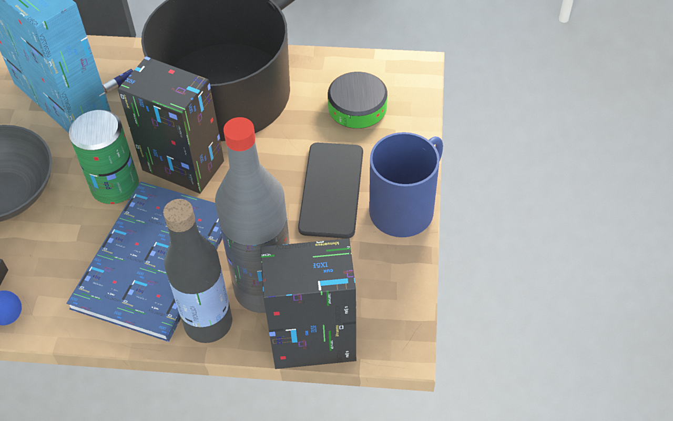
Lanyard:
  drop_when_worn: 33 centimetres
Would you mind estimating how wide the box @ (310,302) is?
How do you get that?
Distance from the camera ≈ 97.6 cm
Edge pixels: (265, 308), (355, 299)
Span in pixels = √((355 − 265)² + (308 − 299)²) = 90 px
Focal length ≈ 920 px
True span = distance from the camera × span in pixels ÷ focal length = 97.6 × 90 ÷ 920 = 9.5 cm
